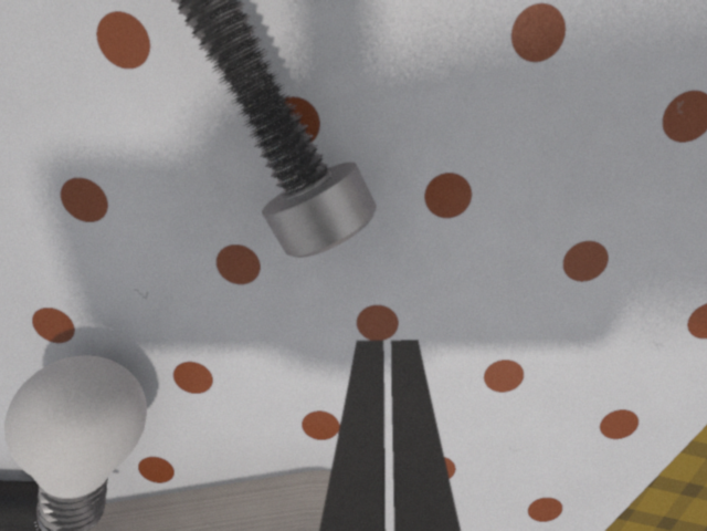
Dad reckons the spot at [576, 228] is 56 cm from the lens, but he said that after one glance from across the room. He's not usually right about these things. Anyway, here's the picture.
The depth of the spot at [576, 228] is 12.5 cm.
